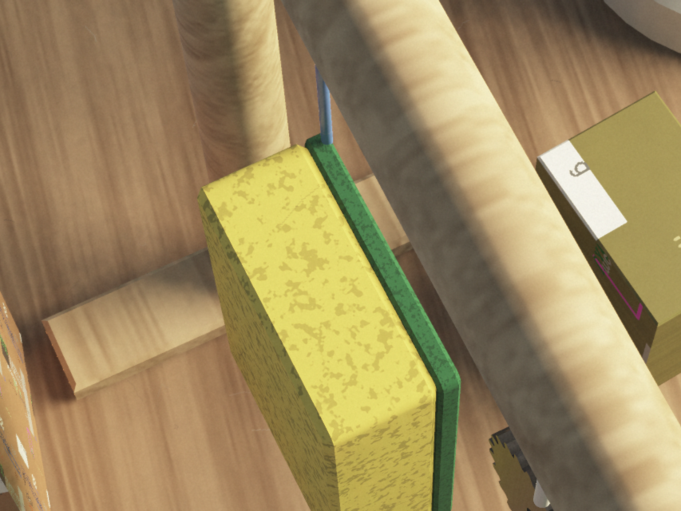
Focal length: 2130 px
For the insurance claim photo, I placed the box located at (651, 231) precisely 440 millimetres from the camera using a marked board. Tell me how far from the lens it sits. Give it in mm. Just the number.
440
